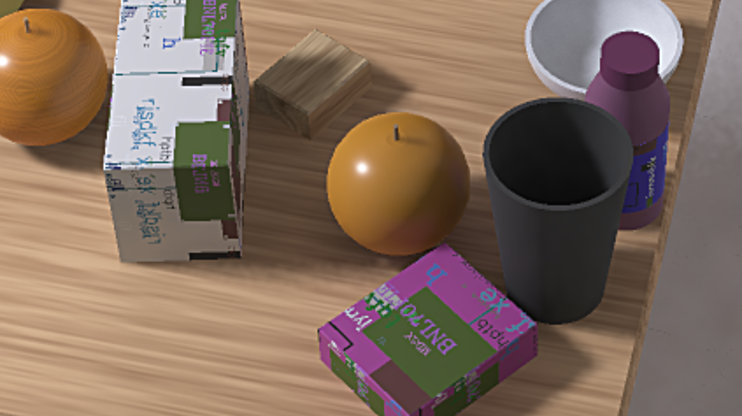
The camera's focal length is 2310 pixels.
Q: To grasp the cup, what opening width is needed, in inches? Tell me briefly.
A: 2.6 inches wide.
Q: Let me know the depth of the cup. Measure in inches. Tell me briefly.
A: 46.8 inches, roughly.
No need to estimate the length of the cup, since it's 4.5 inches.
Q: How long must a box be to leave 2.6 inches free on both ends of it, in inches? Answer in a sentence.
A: That comes to 9.7 inches.
